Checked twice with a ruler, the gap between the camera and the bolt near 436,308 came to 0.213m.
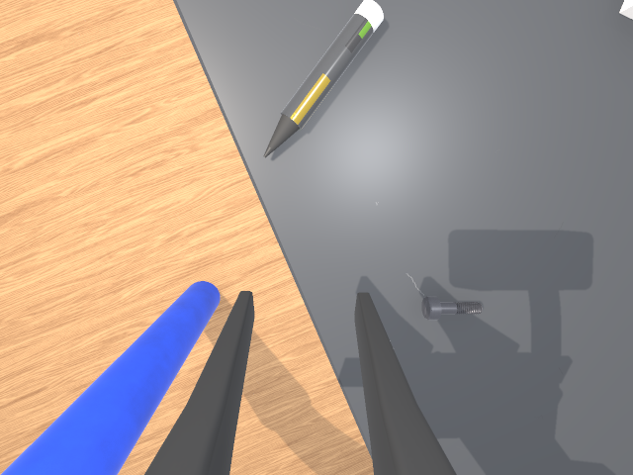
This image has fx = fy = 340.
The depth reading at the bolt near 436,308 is 0.213m.
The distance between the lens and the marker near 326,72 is 0.187m.
